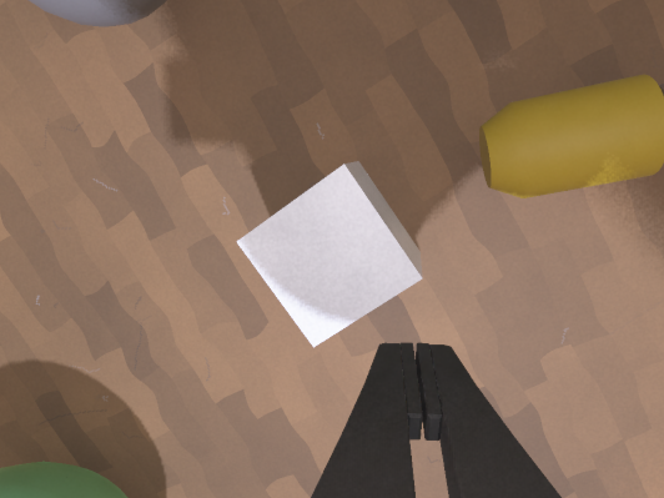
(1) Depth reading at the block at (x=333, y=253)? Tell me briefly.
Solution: Close to 106 mm.
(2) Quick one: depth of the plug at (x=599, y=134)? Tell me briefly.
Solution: Around 100 mm.
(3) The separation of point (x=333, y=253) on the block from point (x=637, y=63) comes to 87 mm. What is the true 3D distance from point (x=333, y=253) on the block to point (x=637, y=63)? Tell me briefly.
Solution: Straight line: 87 mm.
